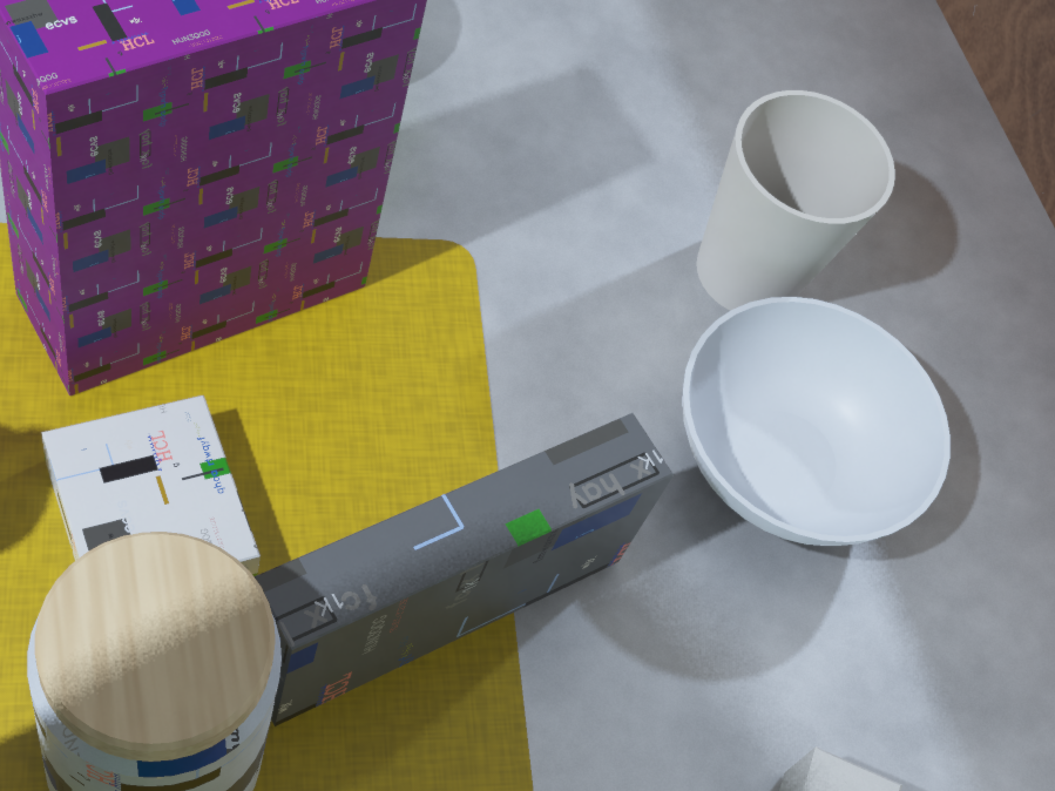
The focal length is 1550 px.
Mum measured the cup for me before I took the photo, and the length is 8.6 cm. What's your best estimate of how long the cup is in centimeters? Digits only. 8.6
